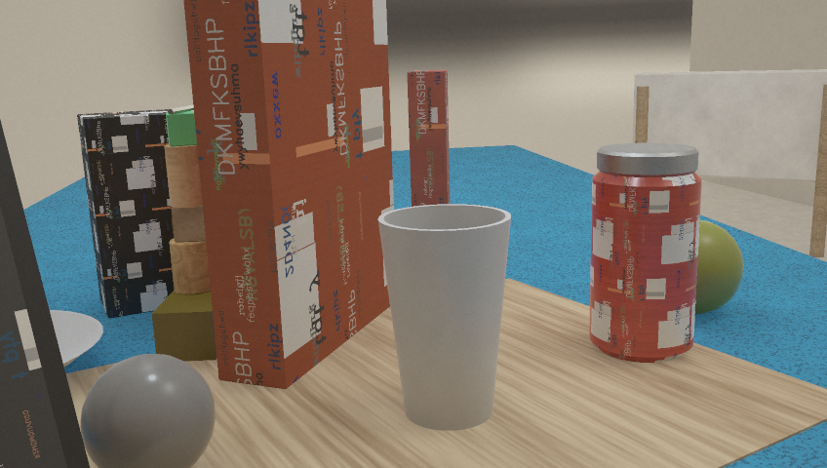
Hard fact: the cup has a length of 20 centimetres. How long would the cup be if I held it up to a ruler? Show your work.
Physical size = 20.0 cm (your figure)
Answer: 20.0 cm
